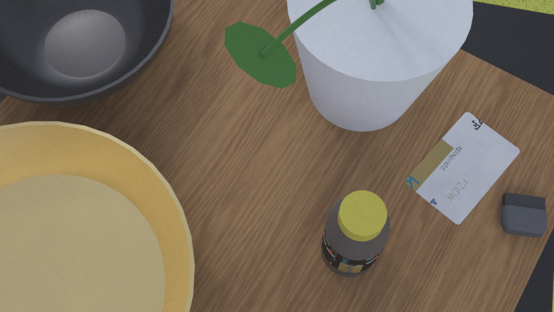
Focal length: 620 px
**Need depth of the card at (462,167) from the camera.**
498 millimeters

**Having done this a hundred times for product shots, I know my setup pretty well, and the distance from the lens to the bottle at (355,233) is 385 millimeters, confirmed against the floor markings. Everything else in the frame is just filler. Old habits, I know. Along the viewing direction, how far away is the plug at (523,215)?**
469 millimeters

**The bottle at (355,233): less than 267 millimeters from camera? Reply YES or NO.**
NO

